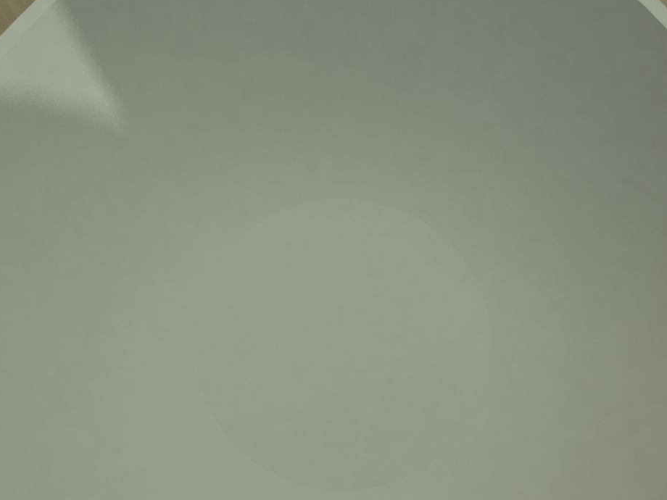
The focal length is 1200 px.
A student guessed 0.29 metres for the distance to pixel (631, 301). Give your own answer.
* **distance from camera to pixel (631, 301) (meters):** 0.252
